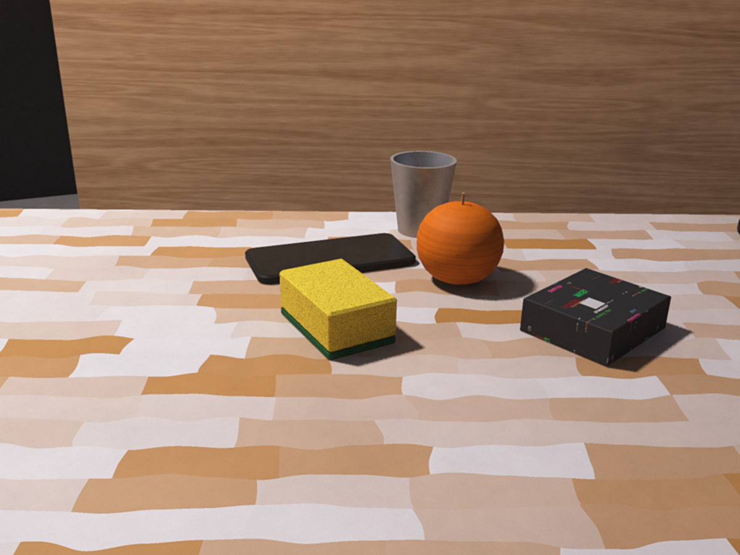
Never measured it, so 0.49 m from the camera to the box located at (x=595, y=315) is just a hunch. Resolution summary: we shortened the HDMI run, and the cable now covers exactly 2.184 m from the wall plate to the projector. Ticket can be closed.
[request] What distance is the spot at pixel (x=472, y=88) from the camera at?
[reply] 1.092 m.
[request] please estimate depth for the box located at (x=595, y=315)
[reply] 0.552 m.
